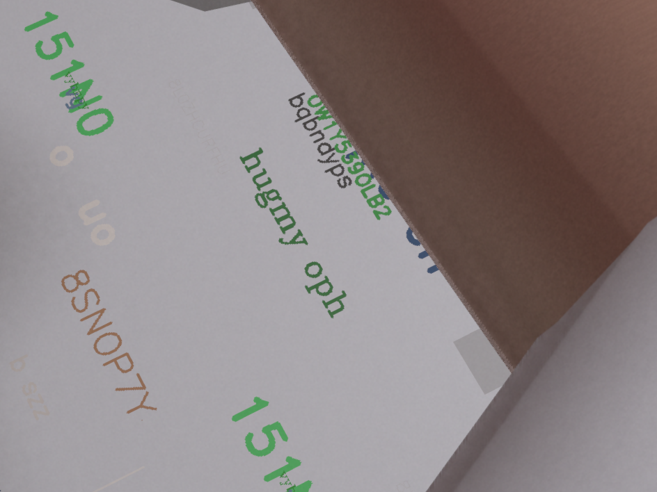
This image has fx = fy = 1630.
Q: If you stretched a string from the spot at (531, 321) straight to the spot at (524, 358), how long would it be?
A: Approx. 6 millimeters.
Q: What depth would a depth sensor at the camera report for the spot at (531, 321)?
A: Approx. 219 millimeters.
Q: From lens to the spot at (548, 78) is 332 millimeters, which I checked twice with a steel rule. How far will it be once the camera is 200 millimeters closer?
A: 132 millimeters.
